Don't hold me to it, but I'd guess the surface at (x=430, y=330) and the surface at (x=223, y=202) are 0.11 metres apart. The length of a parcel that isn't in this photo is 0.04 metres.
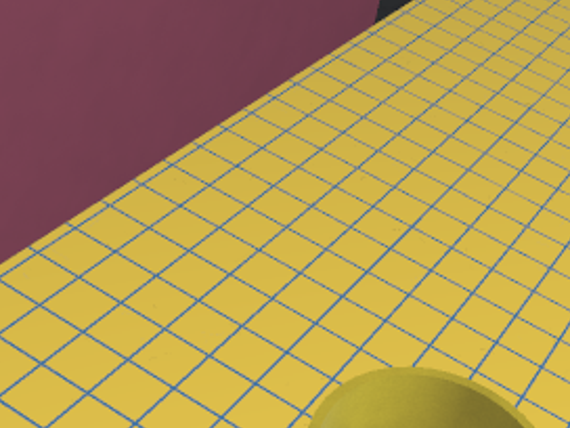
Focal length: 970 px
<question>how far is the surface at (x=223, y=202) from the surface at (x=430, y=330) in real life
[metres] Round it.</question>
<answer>0.12</answer>
